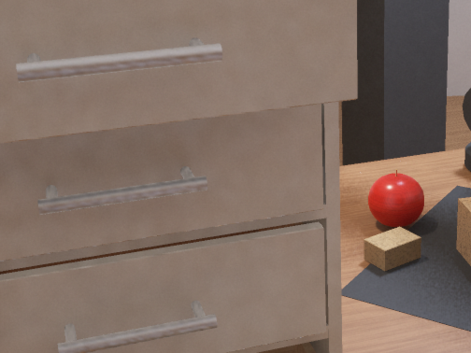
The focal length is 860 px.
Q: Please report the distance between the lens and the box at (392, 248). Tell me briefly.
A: The z-distance from the camera to the box at (392, 248) is 1.119 m.
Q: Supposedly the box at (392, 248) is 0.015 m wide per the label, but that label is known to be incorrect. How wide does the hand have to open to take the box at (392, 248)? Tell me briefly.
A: Measured across, the box at (392, 248) comes to 0.049 m.
